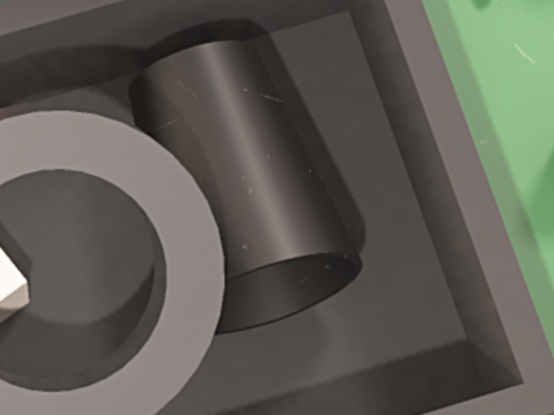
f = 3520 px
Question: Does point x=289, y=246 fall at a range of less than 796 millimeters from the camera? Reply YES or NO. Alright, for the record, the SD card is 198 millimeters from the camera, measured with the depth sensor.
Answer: NO

